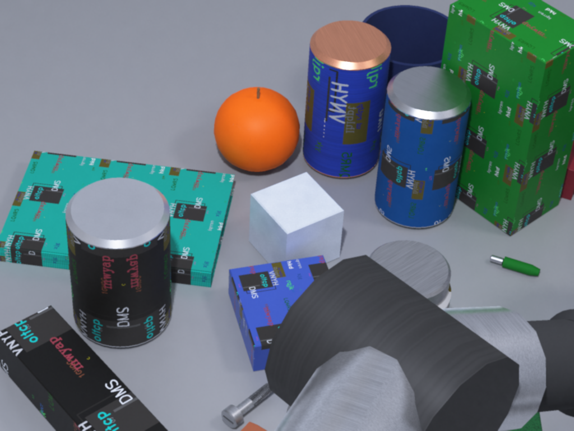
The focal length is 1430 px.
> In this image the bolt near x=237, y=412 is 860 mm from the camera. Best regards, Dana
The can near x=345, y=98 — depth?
roughly 986 mm
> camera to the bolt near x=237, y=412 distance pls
860 mm
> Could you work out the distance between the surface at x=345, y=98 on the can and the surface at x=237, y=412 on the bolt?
roughly 245 mm
